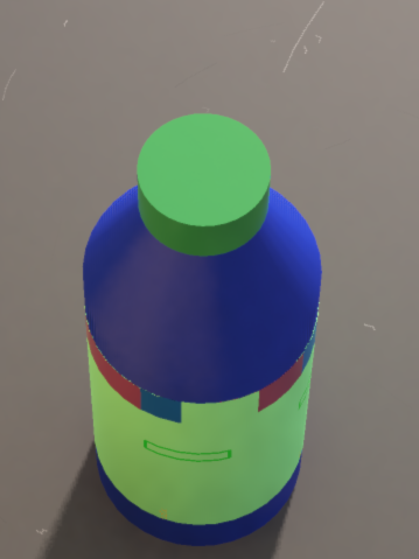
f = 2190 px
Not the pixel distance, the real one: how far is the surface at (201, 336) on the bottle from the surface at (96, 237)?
Approx. 3.9 cm.
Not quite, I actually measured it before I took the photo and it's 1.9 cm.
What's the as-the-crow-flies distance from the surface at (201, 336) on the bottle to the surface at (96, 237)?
1.9 cm.
